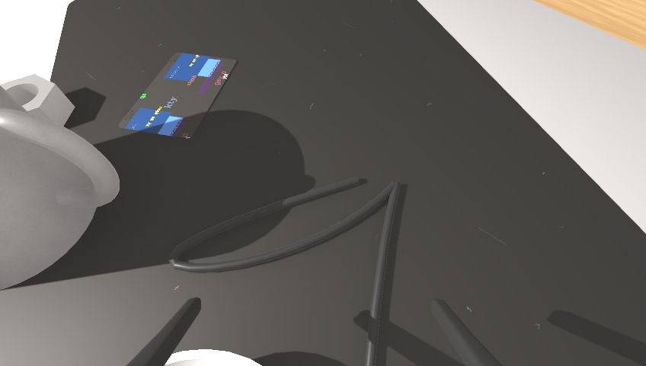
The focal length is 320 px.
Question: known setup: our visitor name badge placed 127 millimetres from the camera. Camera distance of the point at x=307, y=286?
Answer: It's 155 millimetres away.

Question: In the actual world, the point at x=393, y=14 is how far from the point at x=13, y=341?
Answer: Close to 338 millimetres.

